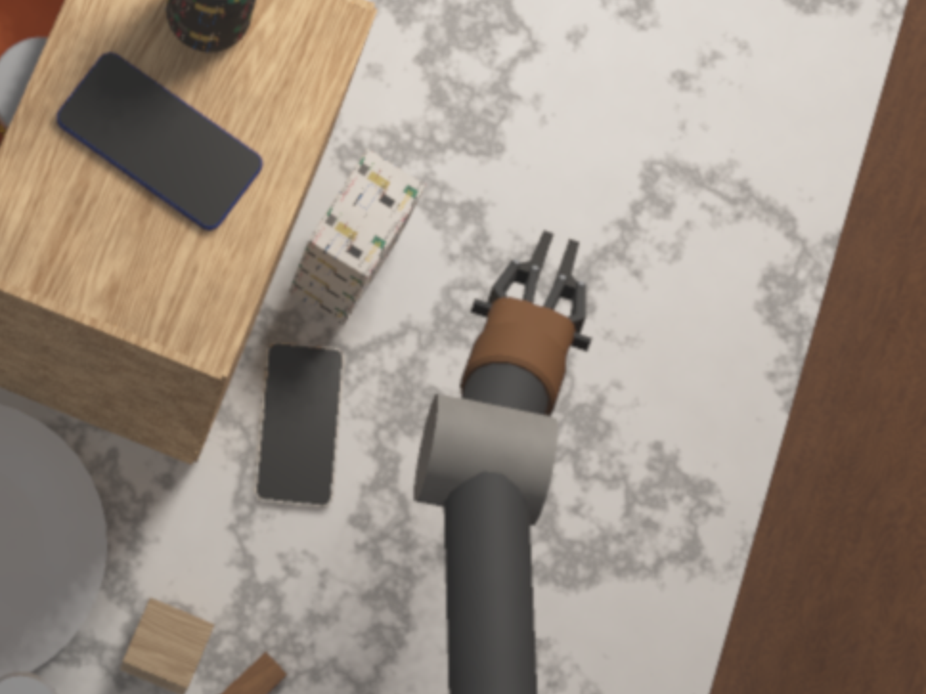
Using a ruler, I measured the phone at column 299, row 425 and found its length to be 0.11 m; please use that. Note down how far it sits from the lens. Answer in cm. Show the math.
True size = 11.0 cm (your figure)
Endpoints: (292, 506), (305, 344)
Apparent size = √((305 - 292)² + (506 - 344)²) = 163 px
Focal length ≈ 2630 px
Distance = focal length · true size / apparent size = 2630 · 11.0 / 163 = 177.5 cm
